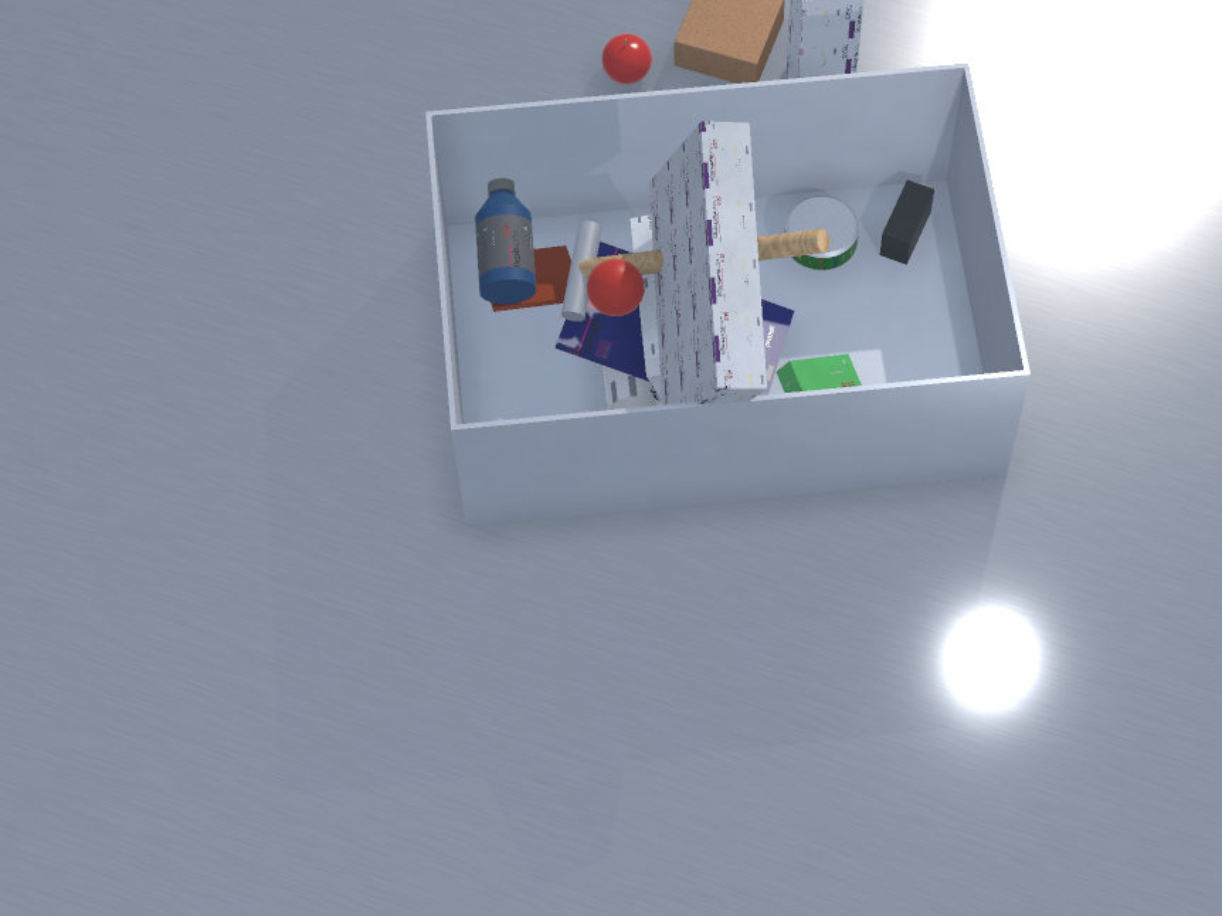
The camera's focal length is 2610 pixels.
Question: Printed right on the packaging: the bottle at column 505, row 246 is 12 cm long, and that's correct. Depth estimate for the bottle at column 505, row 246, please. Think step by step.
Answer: True span = 12.0 cm (your figure)
Opposite edges: (500, 178), (508, 302)
Span in the image = √((508 − 500)² + (302 − 178)²) = 124 px
Distance = focal length × true span / span in the image = 2610 × 12.0 / 124 = 252.6 cm
